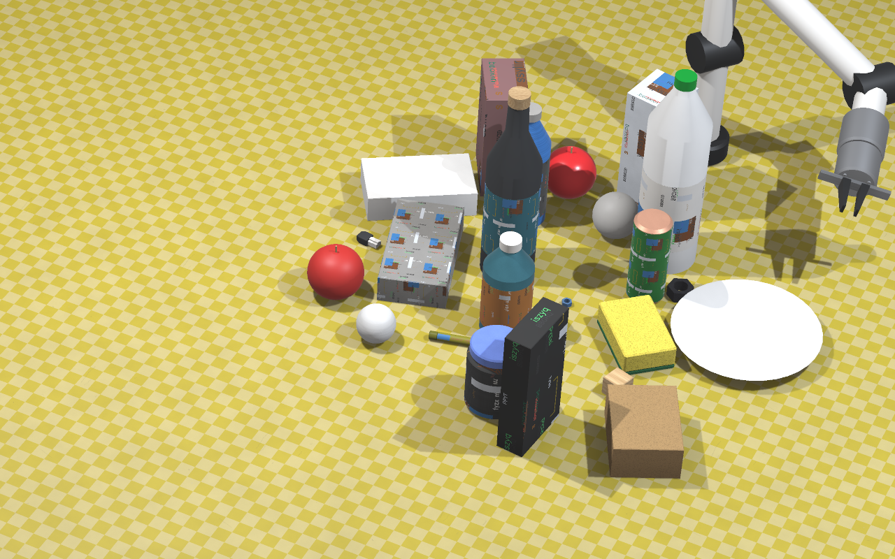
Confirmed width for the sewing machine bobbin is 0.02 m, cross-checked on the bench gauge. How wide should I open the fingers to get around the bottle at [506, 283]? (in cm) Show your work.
Depth ≈ 360.4 cm
Edges: (482, 278), (533, 282)
Size in pixels = √((533 − 482)² + (282 − 278)²) = 51 px
Focal length ≈ 2710 px
Physical size = depth × size in pixels ÷ focal length = 360.4 × 51 ÷ 2710 = 6.8 cm
